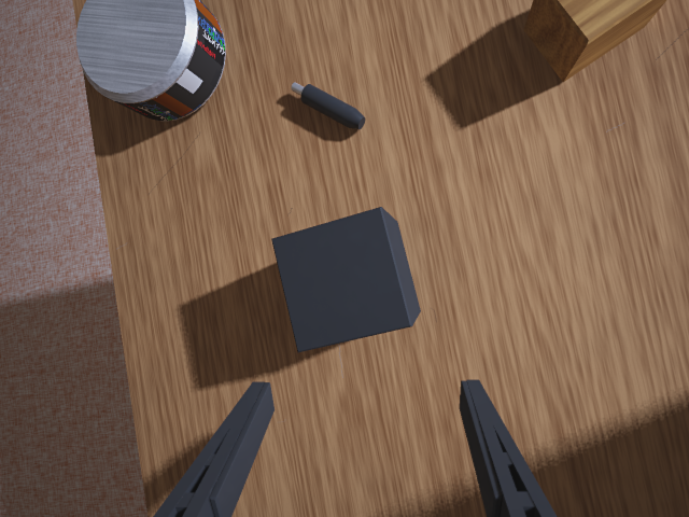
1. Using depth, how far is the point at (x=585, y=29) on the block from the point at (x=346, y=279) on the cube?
6.3 inches.
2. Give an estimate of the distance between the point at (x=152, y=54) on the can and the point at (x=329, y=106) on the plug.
4.2 inches.
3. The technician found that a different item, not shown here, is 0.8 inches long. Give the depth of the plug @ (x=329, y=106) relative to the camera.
8.3 inches.
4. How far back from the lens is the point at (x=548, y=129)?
7.3 inches.
